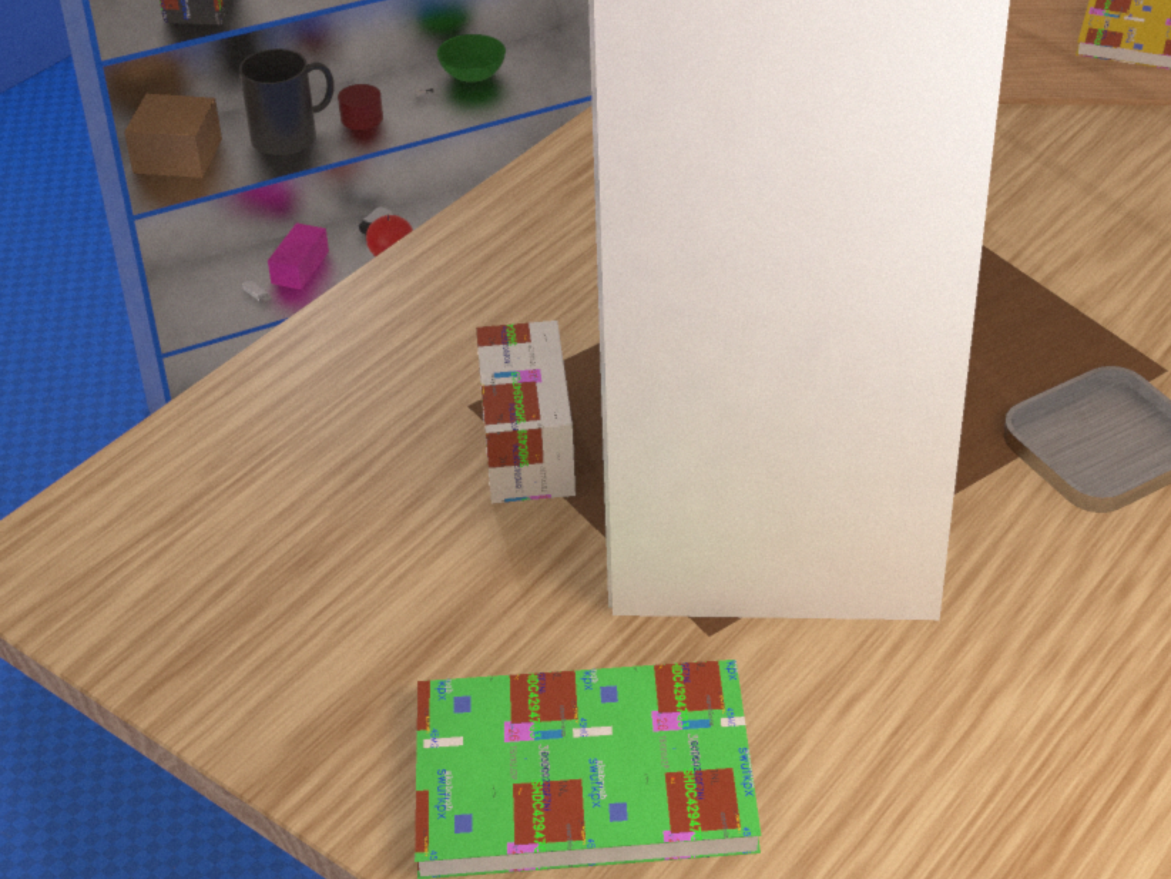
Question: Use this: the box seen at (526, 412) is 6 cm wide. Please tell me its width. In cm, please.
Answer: Based on your figure, 6 cm.

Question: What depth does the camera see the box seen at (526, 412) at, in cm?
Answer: The depth is 146 cm.

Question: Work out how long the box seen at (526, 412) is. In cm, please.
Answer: 13 cm.

